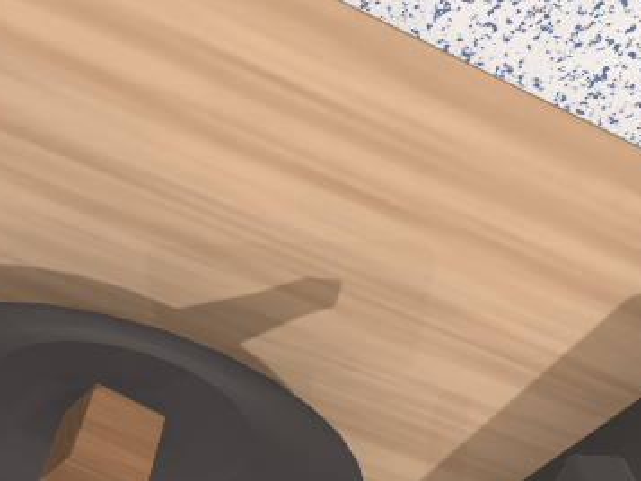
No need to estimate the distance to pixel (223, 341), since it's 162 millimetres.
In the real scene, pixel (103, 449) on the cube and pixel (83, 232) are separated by 63 millimetres, point to point.
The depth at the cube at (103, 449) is 164 millimetres.
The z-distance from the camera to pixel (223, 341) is 162 millimetres.
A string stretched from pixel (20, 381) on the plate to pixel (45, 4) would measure 114 millimetres.
